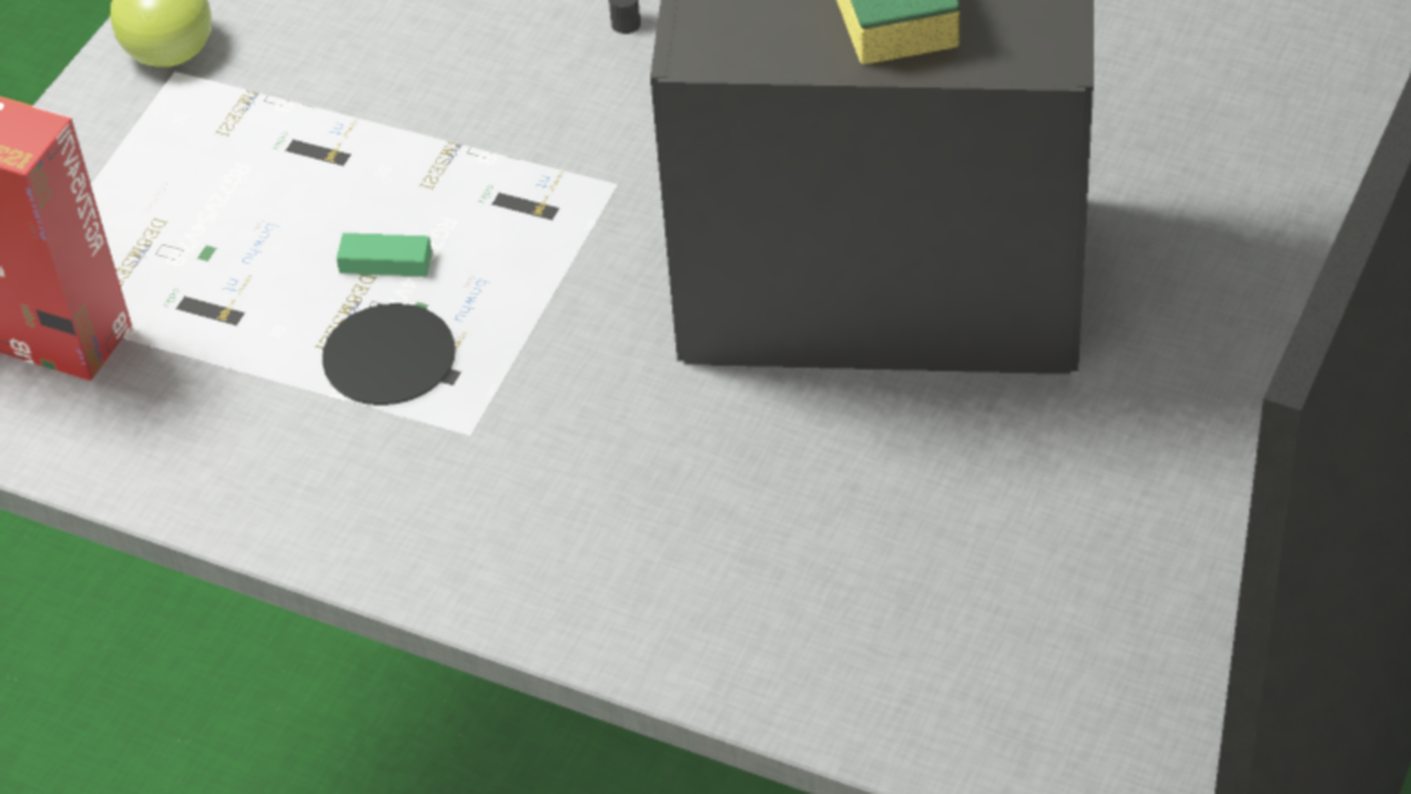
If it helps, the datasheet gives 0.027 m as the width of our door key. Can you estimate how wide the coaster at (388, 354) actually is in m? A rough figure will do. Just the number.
0.1

